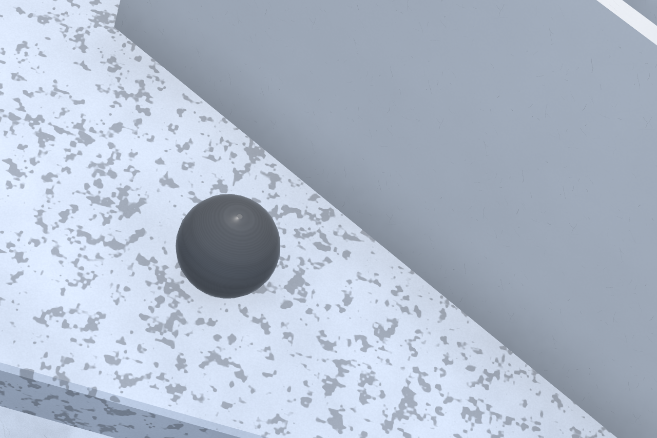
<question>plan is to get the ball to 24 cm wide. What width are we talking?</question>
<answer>Approximately 3.9 cm</answer>
